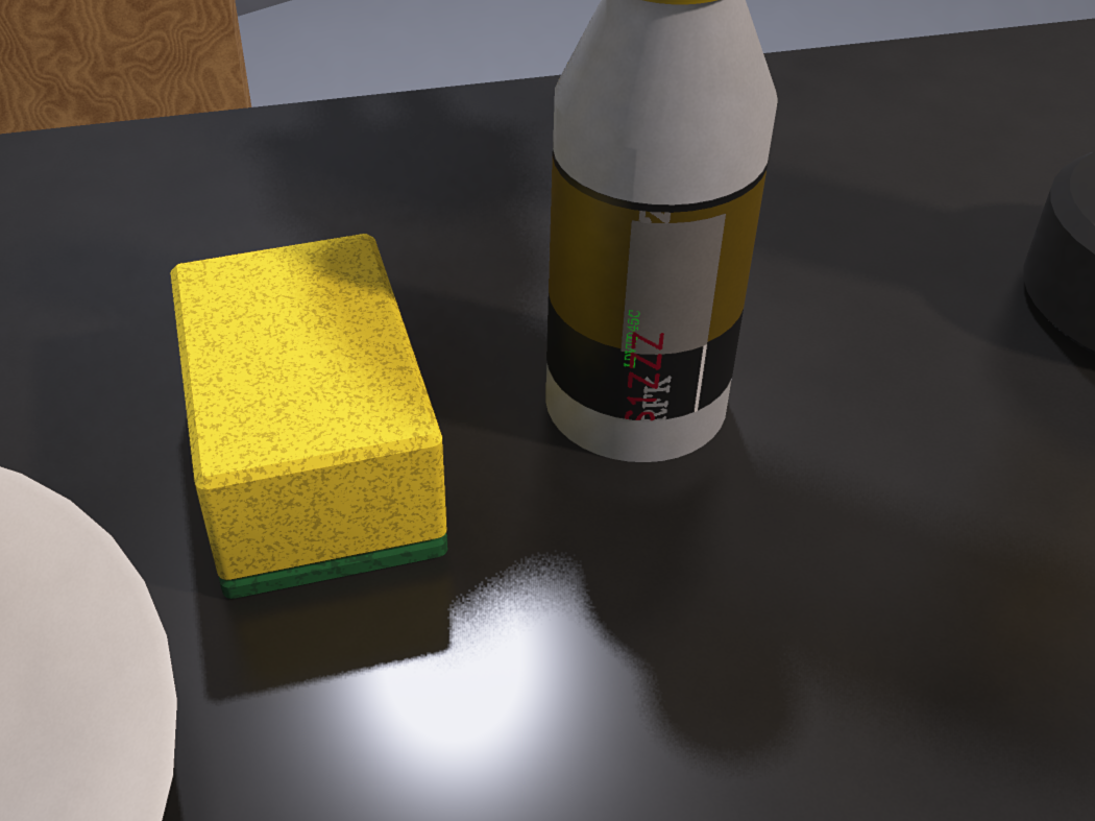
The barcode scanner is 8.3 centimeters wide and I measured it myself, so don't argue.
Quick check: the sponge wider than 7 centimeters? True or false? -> False.
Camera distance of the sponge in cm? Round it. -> 28
